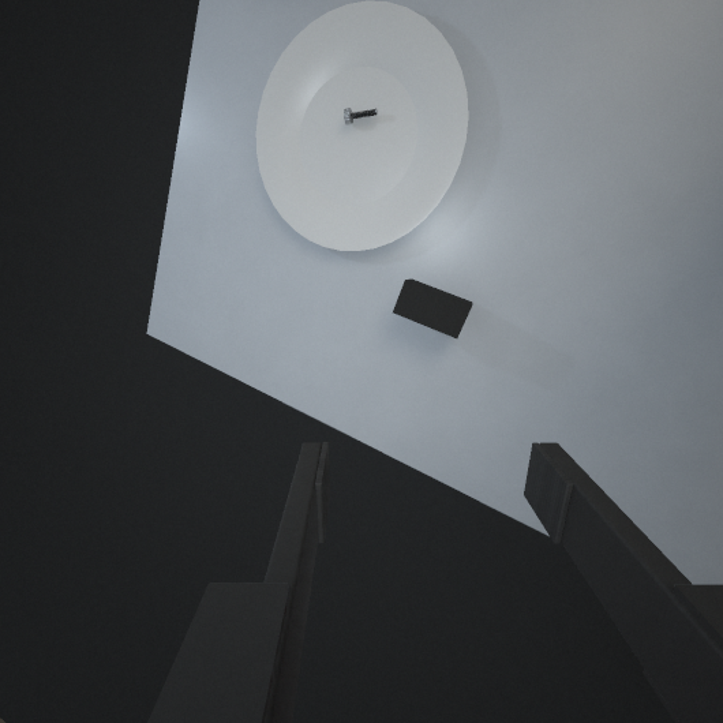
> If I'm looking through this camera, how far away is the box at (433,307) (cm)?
about 36.2 cm
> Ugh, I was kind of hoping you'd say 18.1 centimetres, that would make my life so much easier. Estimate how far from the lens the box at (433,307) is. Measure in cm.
about 36.2 cm
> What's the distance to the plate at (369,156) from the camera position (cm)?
about 38.3 cm
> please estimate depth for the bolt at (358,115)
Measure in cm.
about 36.8 cm
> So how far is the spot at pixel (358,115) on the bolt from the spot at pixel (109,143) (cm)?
about 146.3 cm
